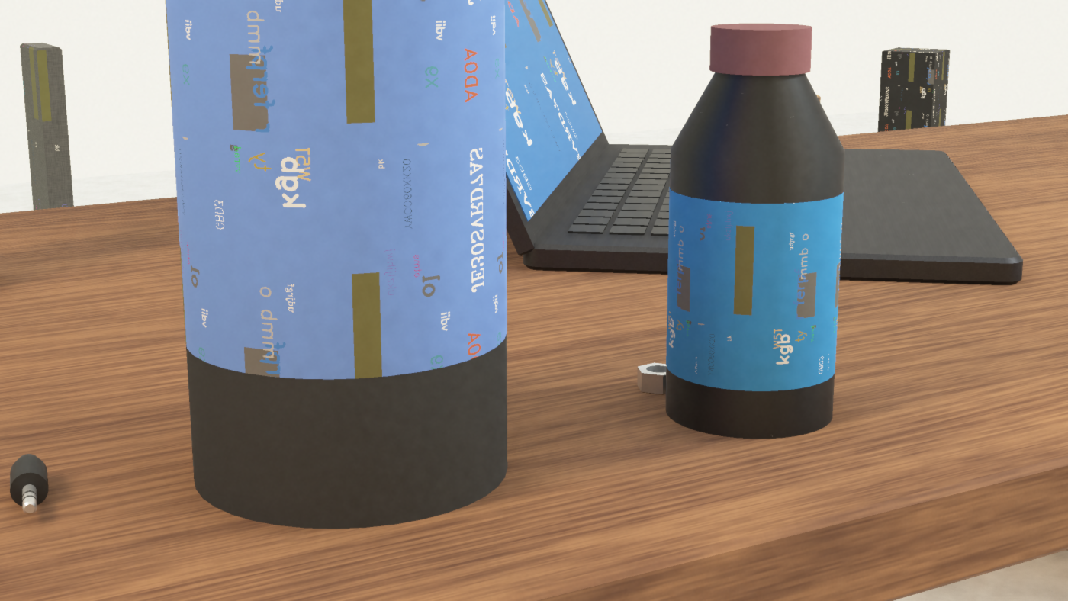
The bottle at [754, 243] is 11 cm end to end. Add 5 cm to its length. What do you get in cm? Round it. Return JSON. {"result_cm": 16}
